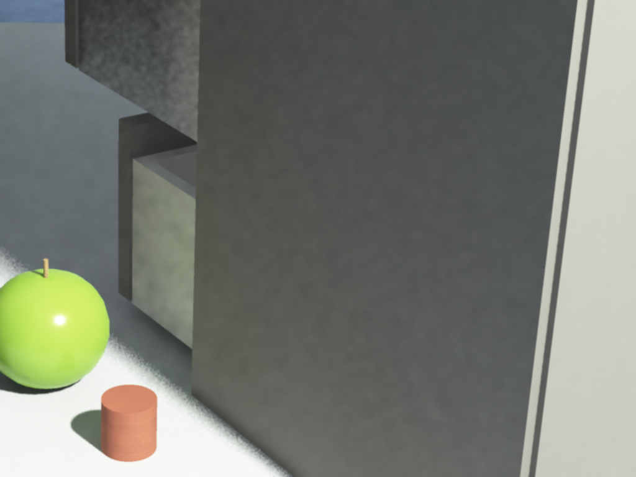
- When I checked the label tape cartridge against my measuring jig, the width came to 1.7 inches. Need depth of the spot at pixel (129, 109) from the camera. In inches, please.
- 50 inches
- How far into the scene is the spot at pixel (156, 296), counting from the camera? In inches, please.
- 37.2 inches
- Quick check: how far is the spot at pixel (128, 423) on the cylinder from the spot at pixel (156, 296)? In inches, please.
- 5 inches
